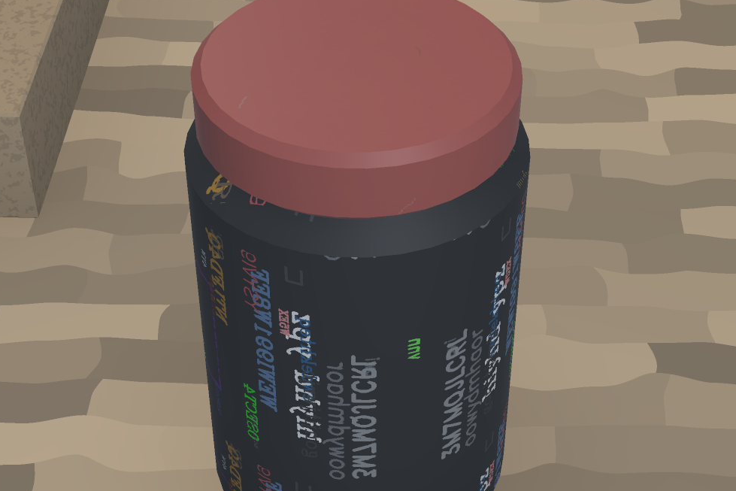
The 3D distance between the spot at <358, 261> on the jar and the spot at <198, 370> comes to 0.121 m.
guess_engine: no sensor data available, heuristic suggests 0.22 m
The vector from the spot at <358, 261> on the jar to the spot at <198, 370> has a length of 0.121 m.
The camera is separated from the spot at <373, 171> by 0.256 m.
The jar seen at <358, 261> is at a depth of 0.265 m.
